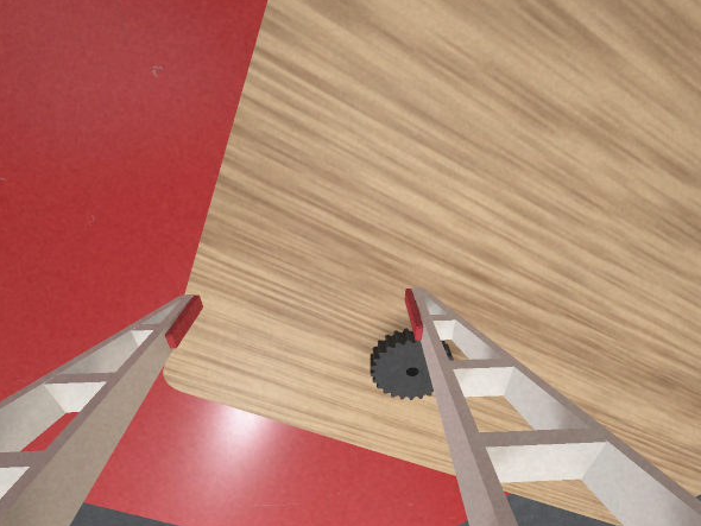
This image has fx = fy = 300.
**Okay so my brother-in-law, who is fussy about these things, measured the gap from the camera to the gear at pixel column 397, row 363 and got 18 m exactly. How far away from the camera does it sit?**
I think there's been a mix-up: it looks like 17.7 centimeters, not 18 m.

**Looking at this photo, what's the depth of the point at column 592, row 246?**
14.9 centimeters

